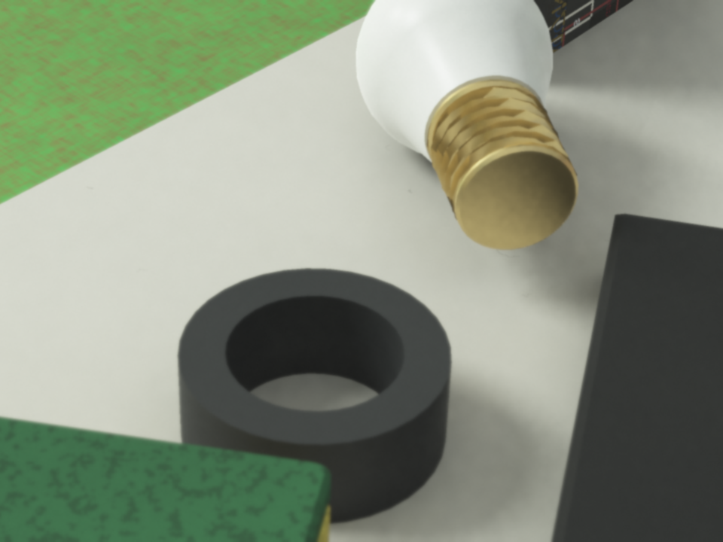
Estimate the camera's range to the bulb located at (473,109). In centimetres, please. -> The depth is 37.6 centimeters.
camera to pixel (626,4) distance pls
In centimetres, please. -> 47.5 centimeters.
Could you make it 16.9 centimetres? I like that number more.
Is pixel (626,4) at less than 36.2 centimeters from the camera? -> no
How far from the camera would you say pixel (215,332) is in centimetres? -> It's roughly 33.9 centimeters from the lens.
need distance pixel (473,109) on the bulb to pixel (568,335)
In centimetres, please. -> Somewhere around 4.9 centimeters.
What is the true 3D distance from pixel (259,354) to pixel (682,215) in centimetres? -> Around 10.6 centimeters, point to point.
